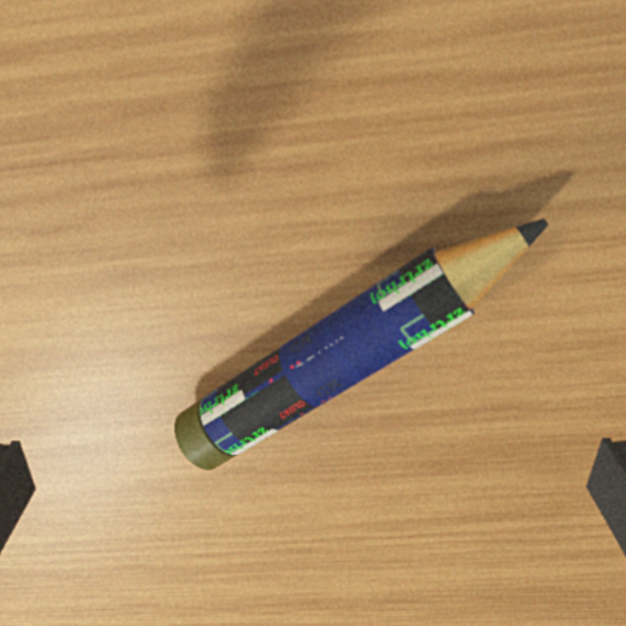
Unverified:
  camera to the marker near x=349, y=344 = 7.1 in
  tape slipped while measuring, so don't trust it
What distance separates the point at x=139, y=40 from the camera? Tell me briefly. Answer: Maybe 4.9 in.
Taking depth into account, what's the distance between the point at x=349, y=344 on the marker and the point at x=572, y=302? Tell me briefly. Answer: My estimate is 2.3 in.
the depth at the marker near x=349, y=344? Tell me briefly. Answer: Depth: 5.2 in.
